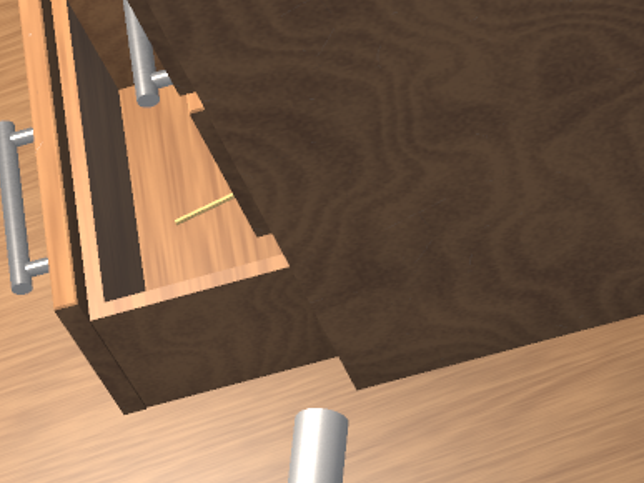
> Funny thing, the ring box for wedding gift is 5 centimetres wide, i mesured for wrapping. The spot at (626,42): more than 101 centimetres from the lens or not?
Yep
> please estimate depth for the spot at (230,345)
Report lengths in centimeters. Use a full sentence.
The depth at the spot at (230,345) is 164 centimetres.
